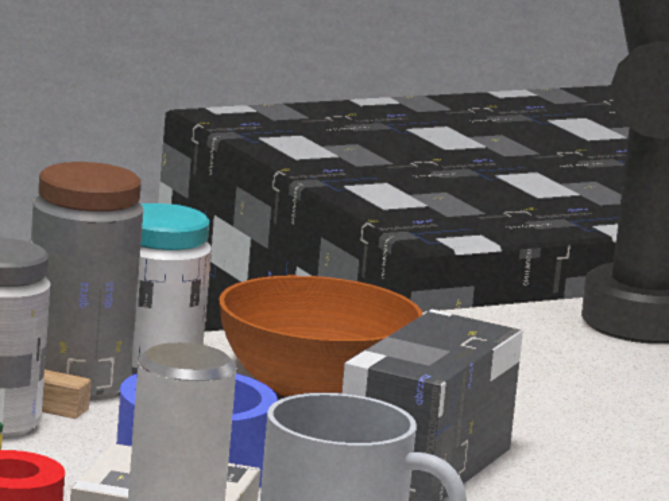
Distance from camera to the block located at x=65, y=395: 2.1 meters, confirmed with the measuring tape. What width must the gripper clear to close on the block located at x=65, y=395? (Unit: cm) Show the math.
Depth ≈ 210.0 cm (your figure)
Edge pixels: (43, 391), (90, 400)
Apparent span = √((90 - 43)² + (400 - 391)²) = 48 px
Focal length ≈ 3320 px
Physical span = depth · apparent span / focal length = 210.0 · 48 / 3320 = 3.0 cm
